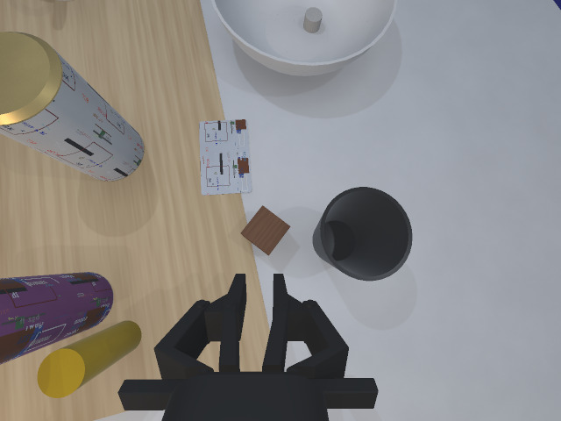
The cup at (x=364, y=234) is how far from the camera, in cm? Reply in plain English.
Its depth is about 25.3 centimeters.
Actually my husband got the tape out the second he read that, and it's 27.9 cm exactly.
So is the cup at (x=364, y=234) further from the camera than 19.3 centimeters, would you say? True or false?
True
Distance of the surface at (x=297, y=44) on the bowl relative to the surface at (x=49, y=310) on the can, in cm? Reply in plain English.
Straight line: 38.9 centimeters.
